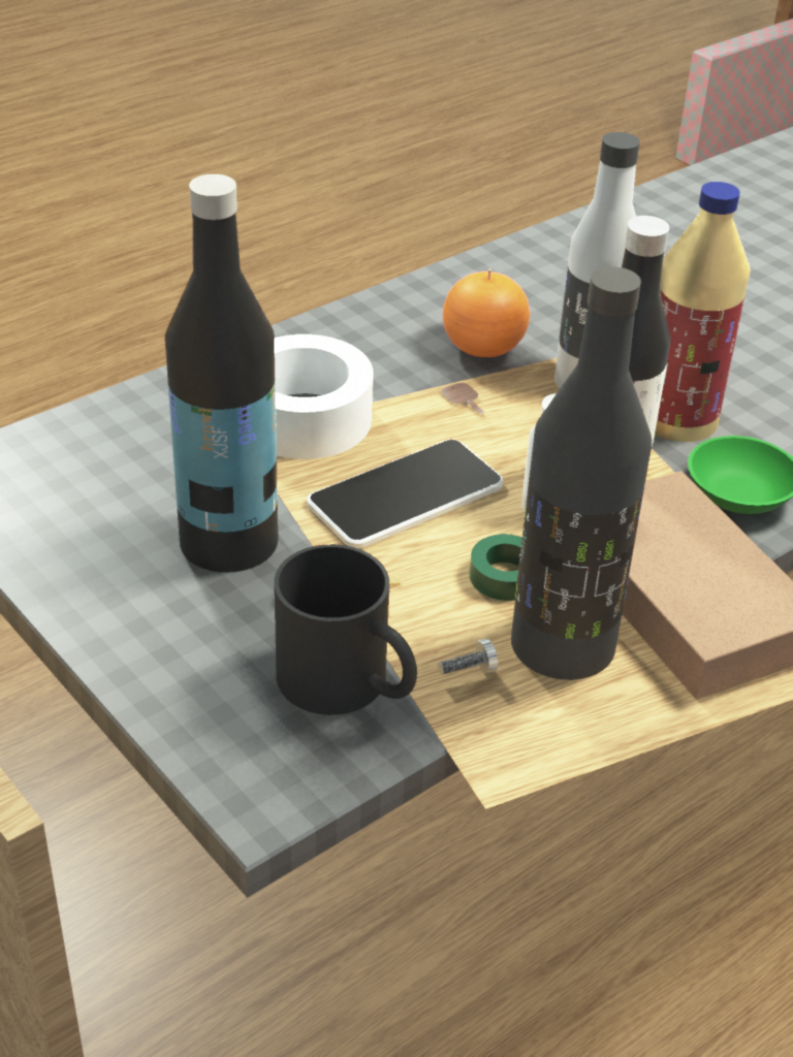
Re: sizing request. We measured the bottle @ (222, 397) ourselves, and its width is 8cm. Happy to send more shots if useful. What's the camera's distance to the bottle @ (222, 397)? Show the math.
True size ≈ 8.0 cm (from the question)
Endpoints: (167, 377), (274, 369)
Apparent size = √((274 - 167)² + (377 - 369)²) = 107 px
Focal length ≈ 1540 px
Distance from the camera = focal length · true size / apparent size = 1540 · 8.0 / 107 = 115.1 cm
